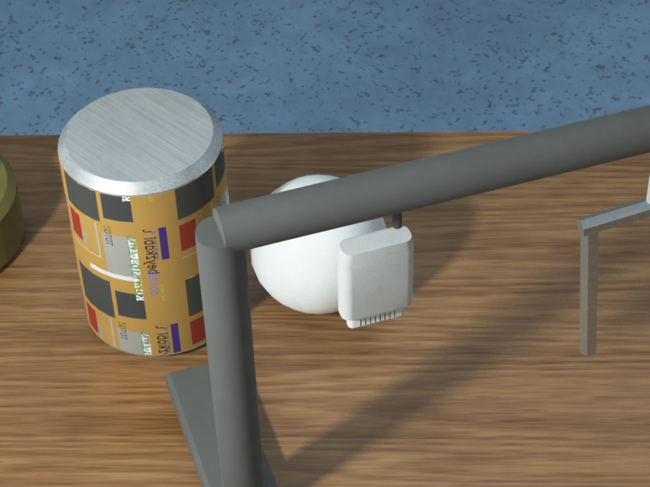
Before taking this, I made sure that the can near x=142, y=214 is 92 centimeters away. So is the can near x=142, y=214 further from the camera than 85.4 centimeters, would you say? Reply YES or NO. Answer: YES
